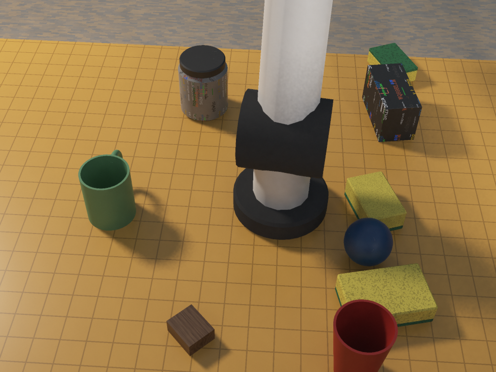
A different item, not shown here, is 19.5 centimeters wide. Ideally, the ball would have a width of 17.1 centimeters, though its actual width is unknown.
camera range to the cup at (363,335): 80.3 centimeters
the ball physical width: 6.4 centimeters
